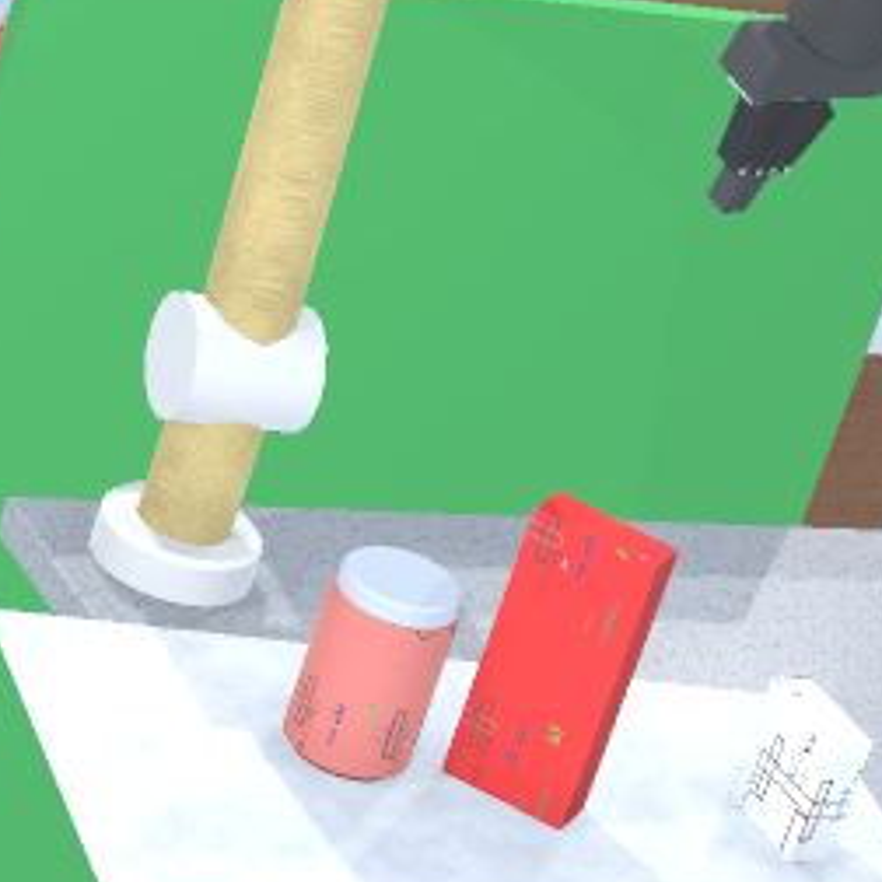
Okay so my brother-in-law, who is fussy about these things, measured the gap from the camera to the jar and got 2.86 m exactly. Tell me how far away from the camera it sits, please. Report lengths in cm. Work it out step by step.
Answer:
Distance from the camera ≈ 286.0 cm, as given
There's nothing to calculate: the depth is 286.0 cm.
